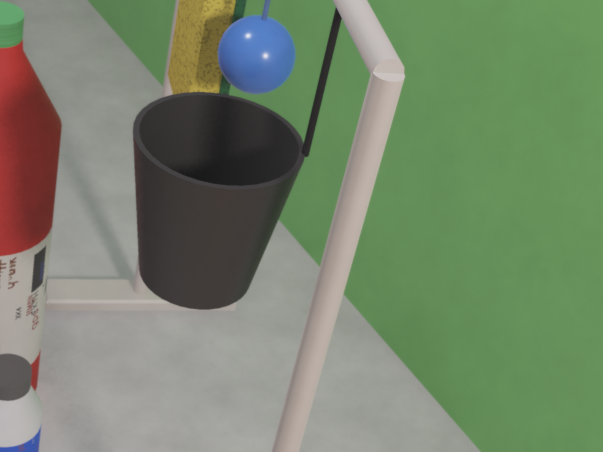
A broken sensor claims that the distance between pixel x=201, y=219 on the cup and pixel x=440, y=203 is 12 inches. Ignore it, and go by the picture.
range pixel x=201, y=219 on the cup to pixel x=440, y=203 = 16.5 inches
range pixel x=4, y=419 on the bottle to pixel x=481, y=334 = 14.4 inches
